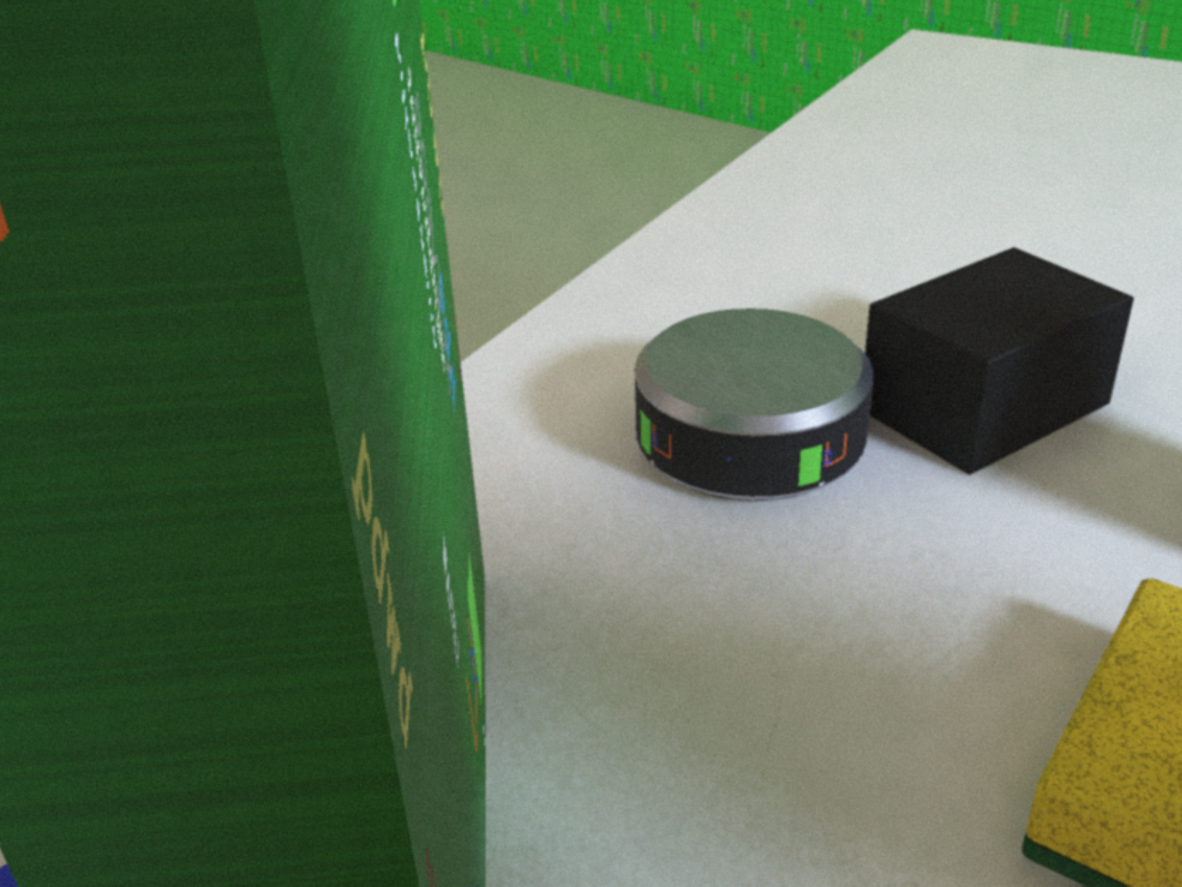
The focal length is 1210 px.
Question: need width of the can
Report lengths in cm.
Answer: Just about 8.1 centimeters.

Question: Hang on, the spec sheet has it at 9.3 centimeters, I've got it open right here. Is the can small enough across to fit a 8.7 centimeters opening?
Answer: no

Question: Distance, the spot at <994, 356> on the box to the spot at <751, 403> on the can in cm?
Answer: It comes to 9.5 centimeters.

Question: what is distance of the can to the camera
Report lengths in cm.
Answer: The camera is 47.1 centimeters from the can.

